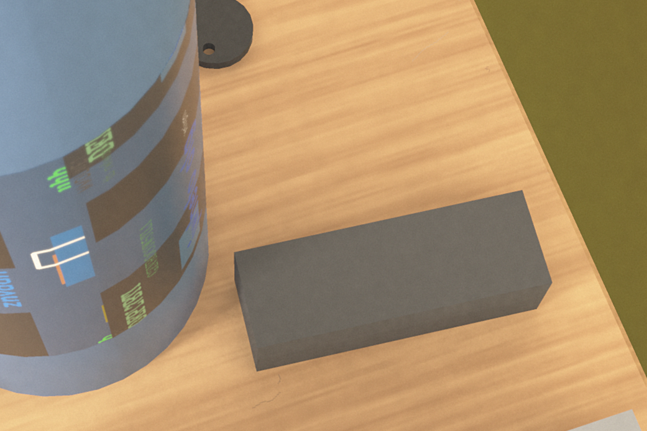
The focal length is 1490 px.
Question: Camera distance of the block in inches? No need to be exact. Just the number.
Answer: 16

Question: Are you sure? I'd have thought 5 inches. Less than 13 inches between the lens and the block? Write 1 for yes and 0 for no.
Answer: 0

